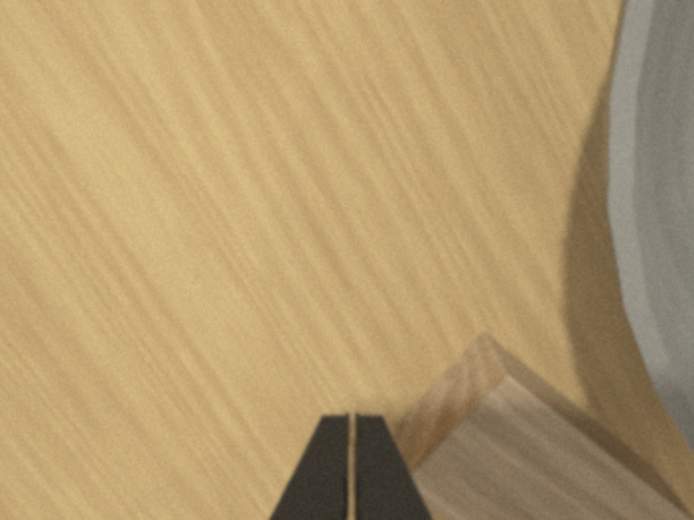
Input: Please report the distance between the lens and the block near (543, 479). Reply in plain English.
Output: Around 11.2 centimeters.
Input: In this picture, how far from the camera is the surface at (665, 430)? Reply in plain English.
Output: Maybe 13.3 centimeters.
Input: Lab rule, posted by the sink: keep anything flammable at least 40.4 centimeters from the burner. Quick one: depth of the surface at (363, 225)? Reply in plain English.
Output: I'd estimate 12.3 centimeters.
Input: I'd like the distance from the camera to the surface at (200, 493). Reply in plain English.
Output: The camera is 13.9 centimeters from the surface at (200, 493).
